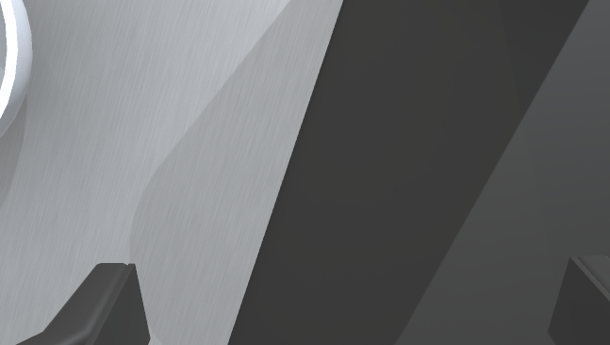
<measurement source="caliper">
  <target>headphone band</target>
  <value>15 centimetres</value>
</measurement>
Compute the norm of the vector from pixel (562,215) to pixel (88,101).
Roughly 15.9 centimetres

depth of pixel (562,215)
Roughly 14.5 centimetres

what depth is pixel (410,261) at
Roughly 14.9 centimetres

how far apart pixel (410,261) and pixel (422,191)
Roughly 2.4 centimetres

